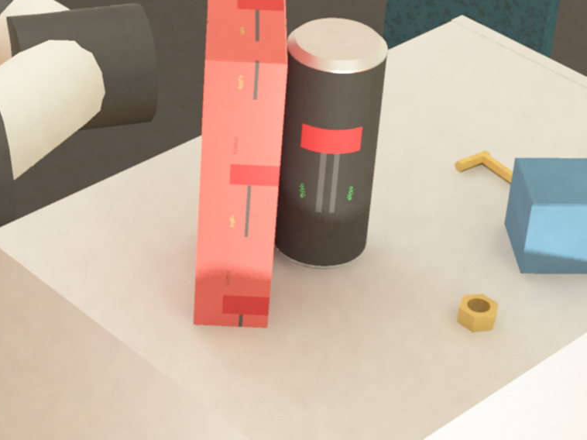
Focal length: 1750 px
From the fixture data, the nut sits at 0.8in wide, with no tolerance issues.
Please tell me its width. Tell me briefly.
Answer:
0.8in wide.
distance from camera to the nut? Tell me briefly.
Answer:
37.4in from the camera.
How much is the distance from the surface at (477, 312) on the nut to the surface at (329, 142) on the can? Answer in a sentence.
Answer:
It comes to 4.8in.
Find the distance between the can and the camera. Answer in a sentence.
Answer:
That's 37.2in.
